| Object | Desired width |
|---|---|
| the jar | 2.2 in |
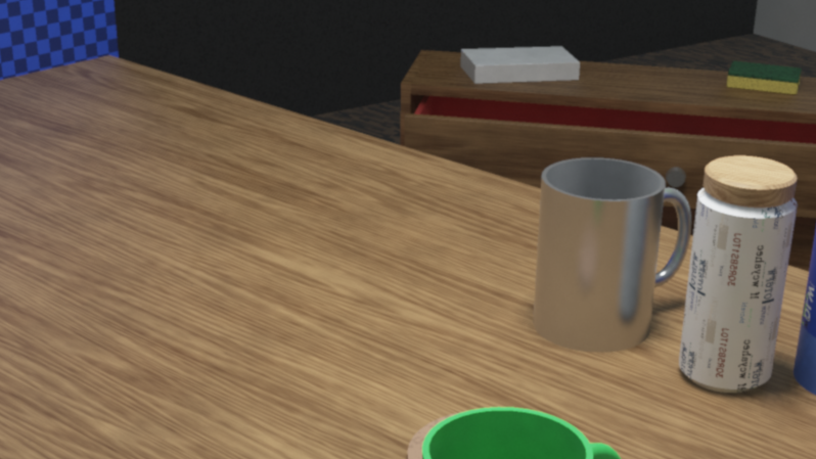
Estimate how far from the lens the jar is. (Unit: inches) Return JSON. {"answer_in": 33.8}
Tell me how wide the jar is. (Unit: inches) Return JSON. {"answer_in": 2.4}
